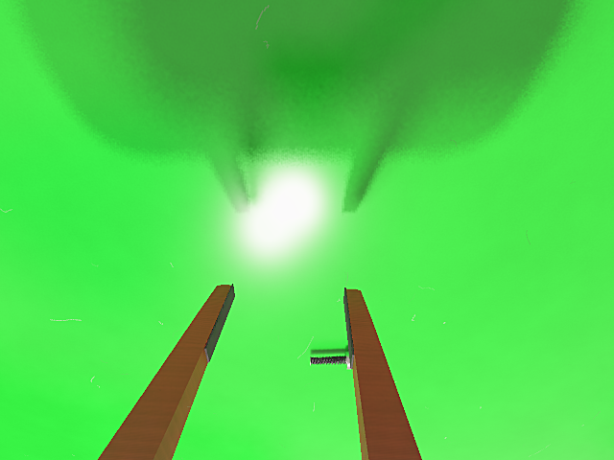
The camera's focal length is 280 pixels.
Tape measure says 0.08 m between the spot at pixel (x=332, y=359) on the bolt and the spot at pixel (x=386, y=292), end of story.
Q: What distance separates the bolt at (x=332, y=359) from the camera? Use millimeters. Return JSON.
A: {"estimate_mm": 248}
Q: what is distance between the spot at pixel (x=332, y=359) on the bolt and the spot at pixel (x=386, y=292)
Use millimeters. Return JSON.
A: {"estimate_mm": 80}
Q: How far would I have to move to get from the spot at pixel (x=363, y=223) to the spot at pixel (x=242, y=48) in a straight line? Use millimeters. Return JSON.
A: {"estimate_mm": 124}
